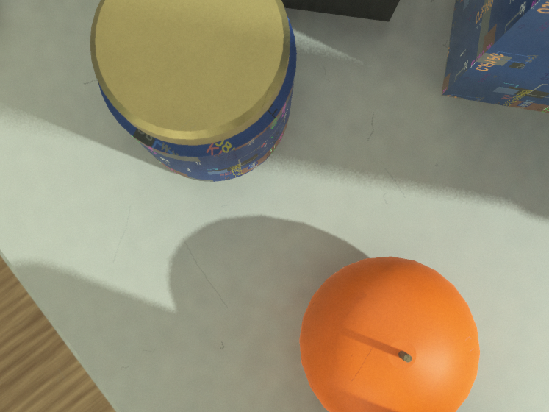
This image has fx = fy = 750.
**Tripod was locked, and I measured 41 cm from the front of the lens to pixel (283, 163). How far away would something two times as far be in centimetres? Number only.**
82

